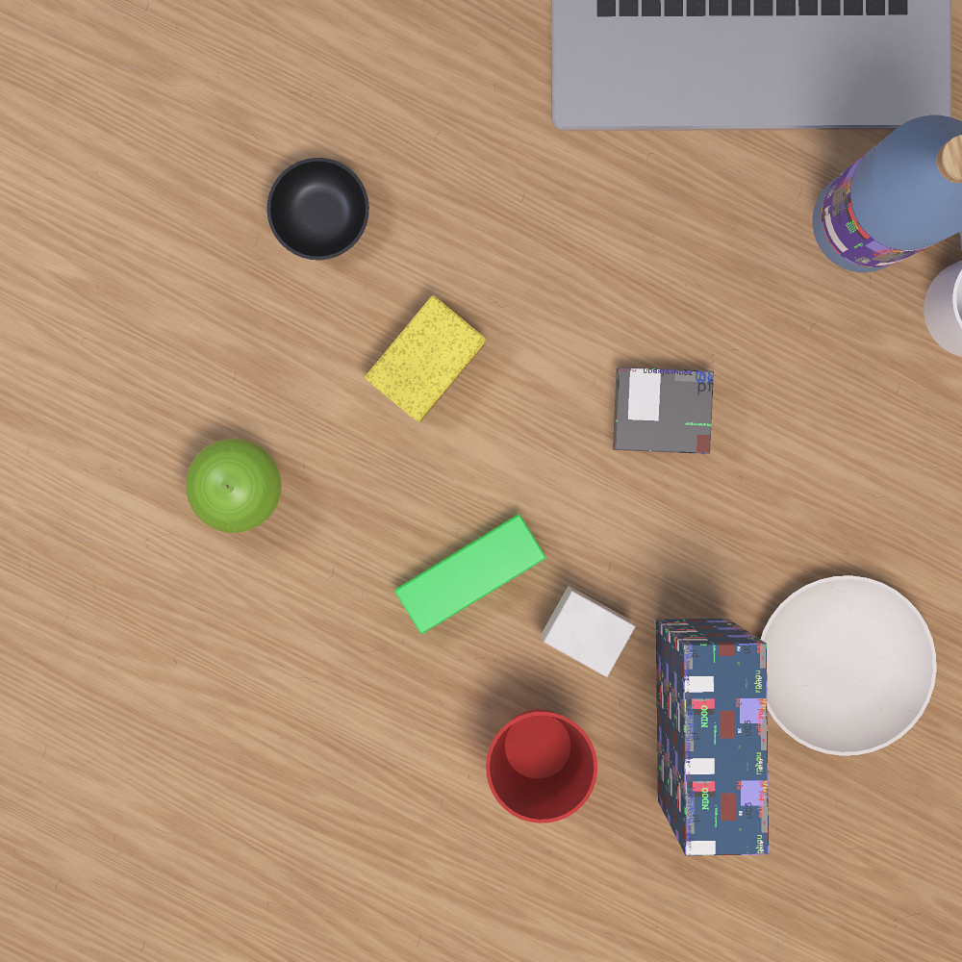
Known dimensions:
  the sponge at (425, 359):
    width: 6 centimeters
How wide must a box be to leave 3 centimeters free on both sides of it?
It works out to 12 centimeters.
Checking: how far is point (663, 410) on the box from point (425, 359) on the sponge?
Straight line: 21 centimeters.
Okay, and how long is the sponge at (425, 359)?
9 centimeters.
